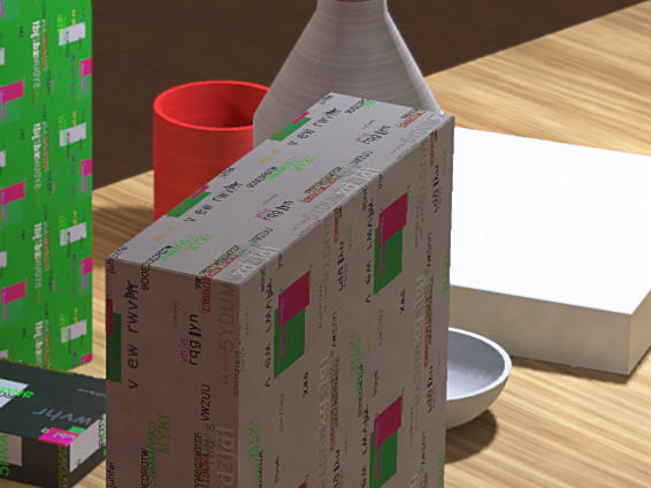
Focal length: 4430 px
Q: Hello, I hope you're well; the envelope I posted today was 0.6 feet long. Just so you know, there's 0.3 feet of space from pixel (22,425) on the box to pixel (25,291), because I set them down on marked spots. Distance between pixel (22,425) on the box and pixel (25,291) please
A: 0.3 feet
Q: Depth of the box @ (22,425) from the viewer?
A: 6.2 feet
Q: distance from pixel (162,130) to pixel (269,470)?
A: 1.9 feet
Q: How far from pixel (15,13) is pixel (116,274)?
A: 1.4 feet
